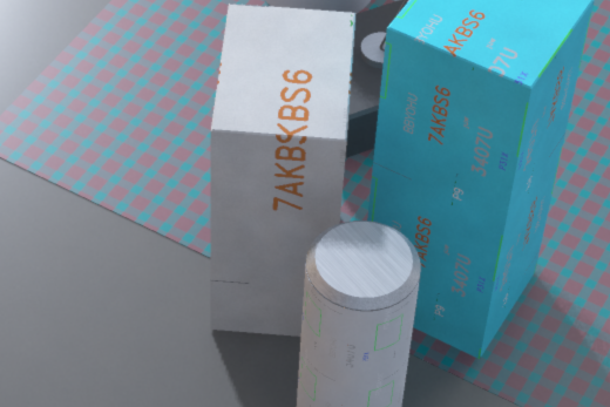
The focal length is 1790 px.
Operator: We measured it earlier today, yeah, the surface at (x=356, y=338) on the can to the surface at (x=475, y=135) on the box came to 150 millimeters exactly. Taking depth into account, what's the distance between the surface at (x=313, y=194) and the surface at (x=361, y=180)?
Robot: approx. 227 millimeters
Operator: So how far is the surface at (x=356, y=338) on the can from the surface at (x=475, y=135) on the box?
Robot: 150 millimeters
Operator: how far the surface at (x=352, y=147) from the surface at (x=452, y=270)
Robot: approx. 201 millimeters
